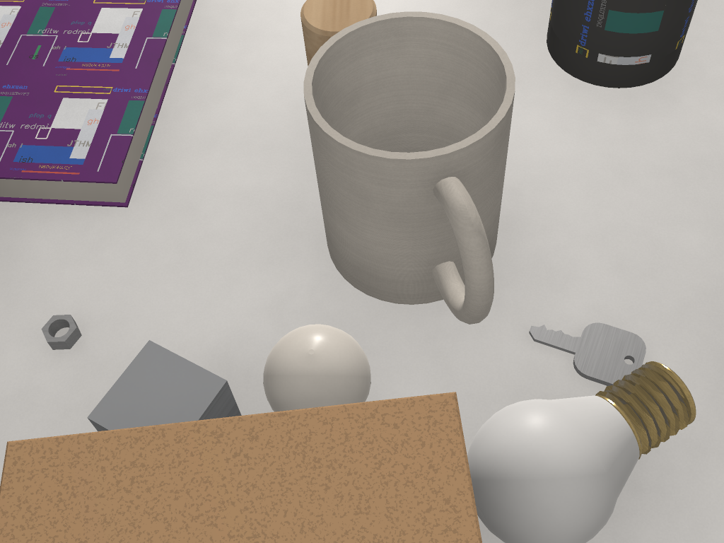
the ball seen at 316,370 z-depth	11.5 inches
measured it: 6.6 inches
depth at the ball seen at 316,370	6.6 inches
